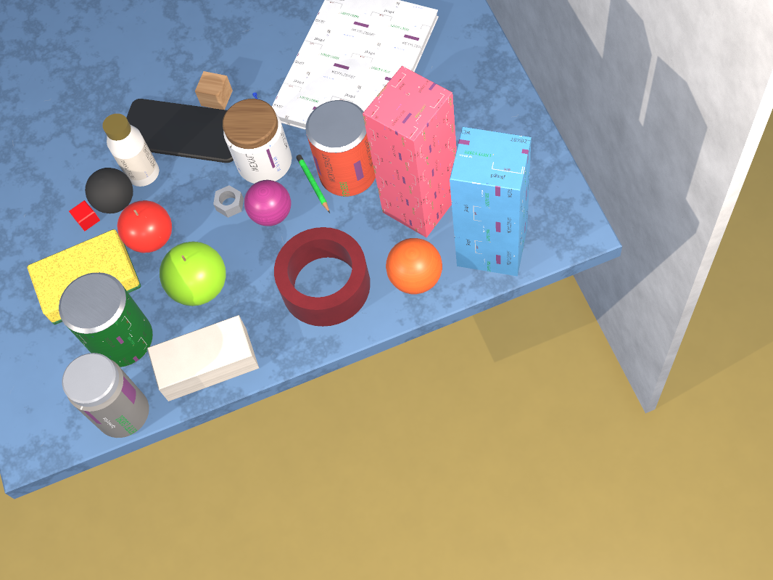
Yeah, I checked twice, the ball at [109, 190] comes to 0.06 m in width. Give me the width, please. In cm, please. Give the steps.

Actual size = 6.0 cm (given)
No estimate is needed, so the answer is 6.0 cm.
